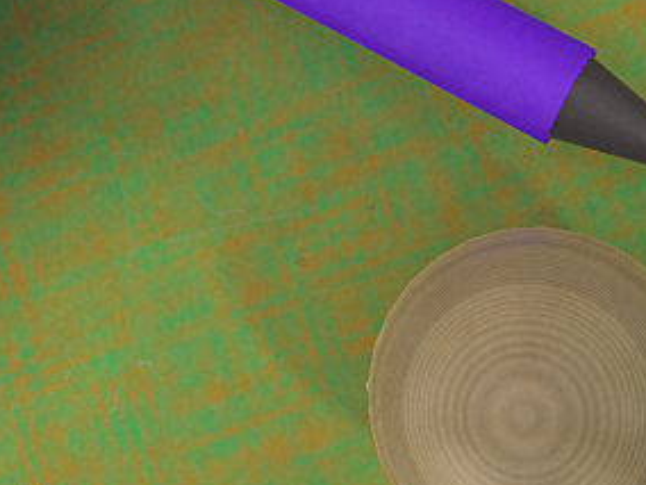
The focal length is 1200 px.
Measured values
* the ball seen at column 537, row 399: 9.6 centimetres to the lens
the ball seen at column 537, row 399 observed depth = 9.6 centimetres
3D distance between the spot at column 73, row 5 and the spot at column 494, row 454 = 7.5 centimetres
